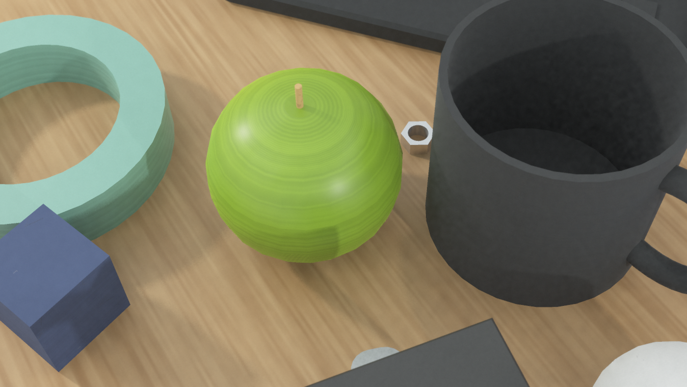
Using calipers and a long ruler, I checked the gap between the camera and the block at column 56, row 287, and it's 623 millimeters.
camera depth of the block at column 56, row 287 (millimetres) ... 623
